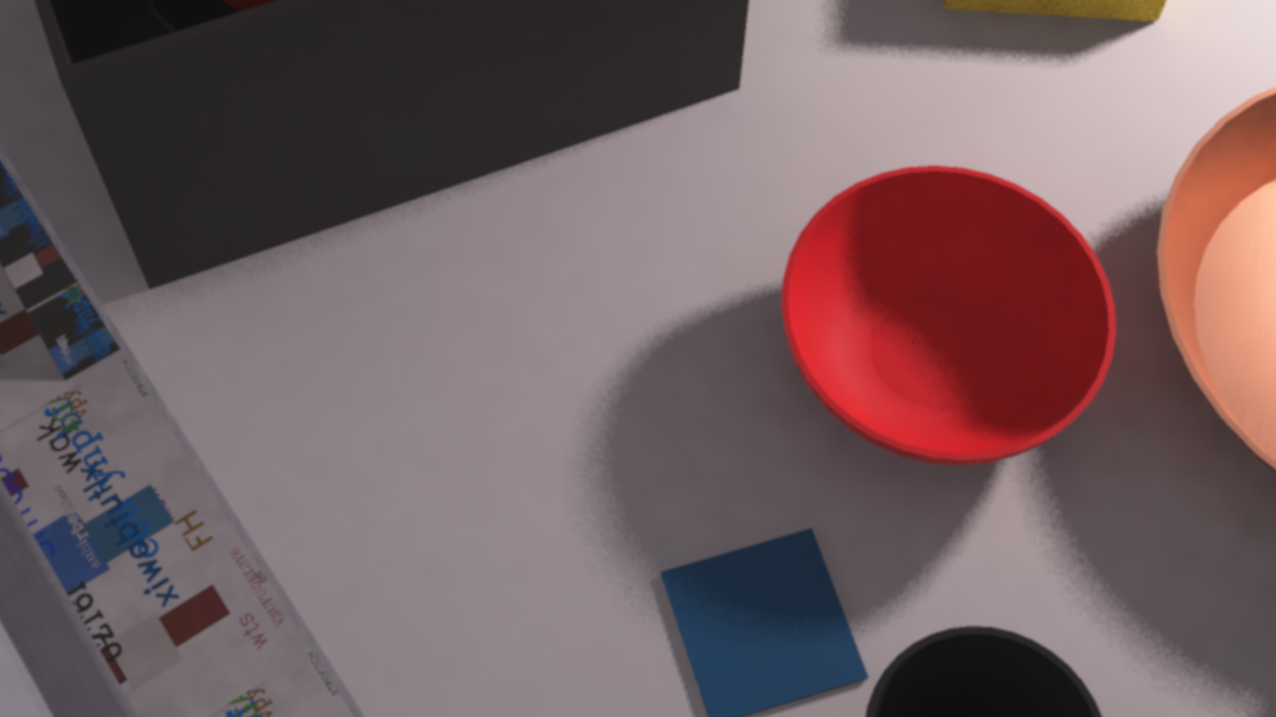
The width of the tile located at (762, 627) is 7 cm.
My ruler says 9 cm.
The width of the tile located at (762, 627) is 9 cm.
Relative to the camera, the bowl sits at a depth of 116 cm.
